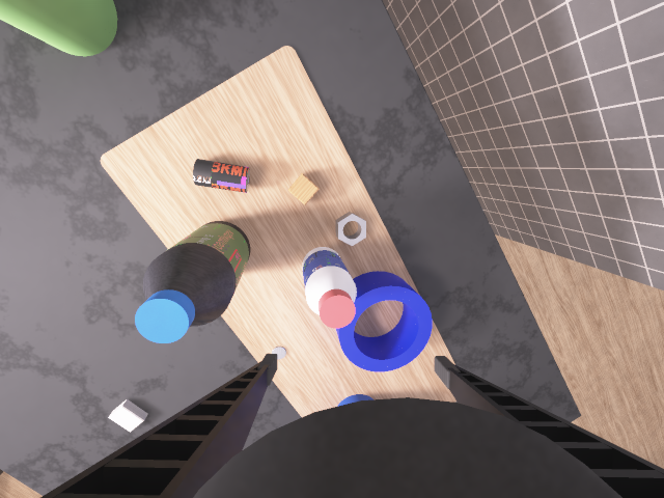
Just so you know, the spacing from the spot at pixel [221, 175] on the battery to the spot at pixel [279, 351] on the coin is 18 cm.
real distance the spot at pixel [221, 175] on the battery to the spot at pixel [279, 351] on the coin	18 cm
